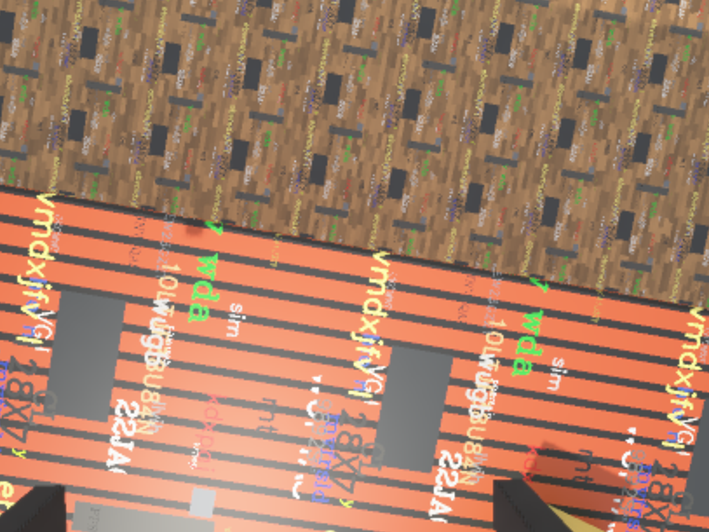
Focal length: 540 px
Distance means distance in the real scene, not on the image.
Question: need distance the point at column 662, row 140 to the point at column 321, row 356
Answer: 107.5cm

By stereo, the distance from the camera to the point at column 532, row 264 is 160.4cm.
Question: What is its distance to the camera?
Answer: 160.4cm

